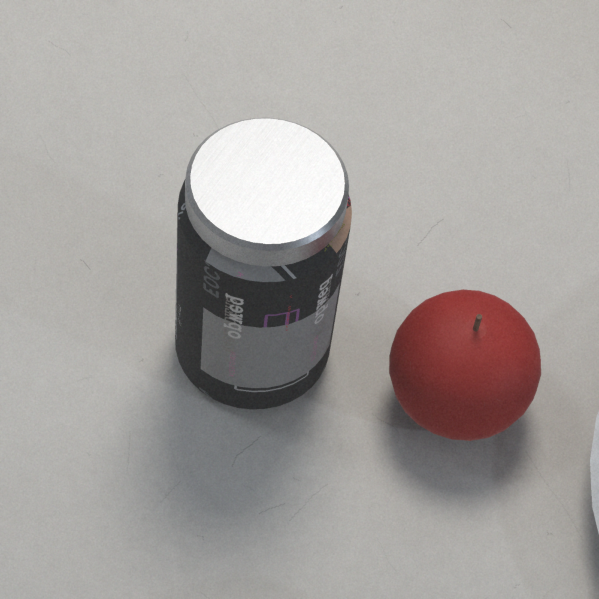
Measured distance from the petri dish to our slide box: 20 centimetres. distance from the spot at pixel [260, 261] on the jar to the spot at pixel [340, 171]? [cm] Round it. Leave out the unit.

5

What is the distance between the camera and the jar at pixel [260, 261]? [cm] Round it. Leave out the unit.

69

